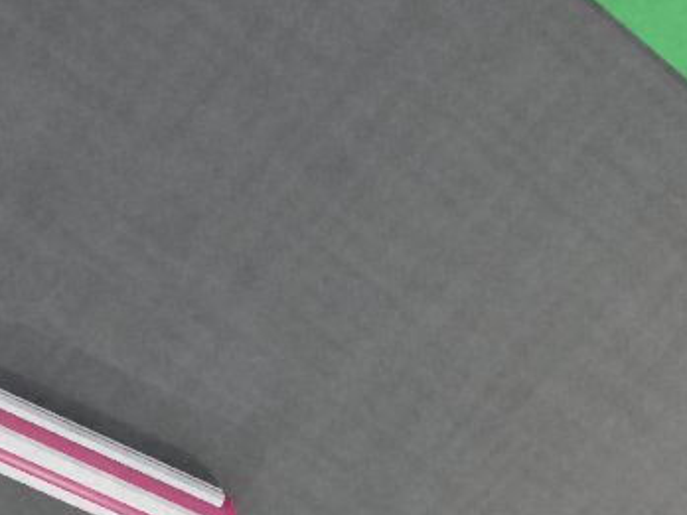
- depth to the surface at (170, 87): 23 centimetres.
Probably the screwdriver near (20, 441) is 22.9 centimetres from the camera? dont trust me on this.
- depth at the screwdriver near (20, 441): 23.7 centimetres.
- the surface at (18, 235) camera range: 23.9 centimetres.
